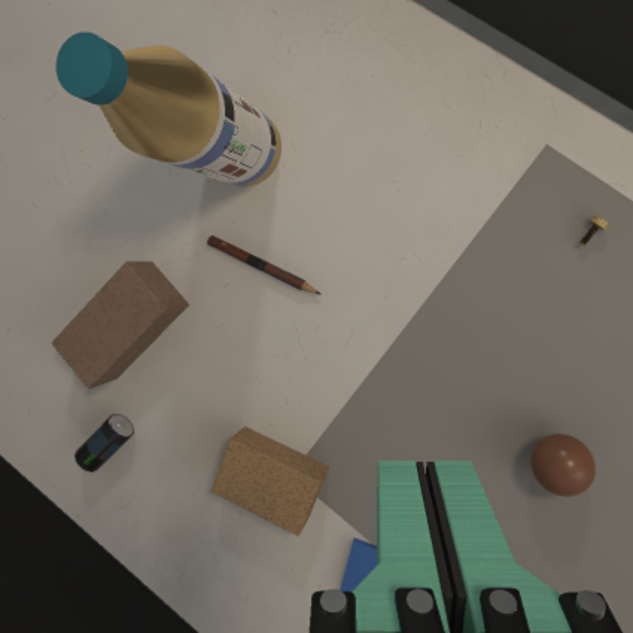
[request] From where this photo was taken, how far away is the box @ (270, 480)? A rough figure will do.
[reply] 43 cm
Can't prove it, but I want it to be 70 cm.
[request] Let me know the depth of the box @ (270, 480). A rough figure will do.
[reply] 43 cm
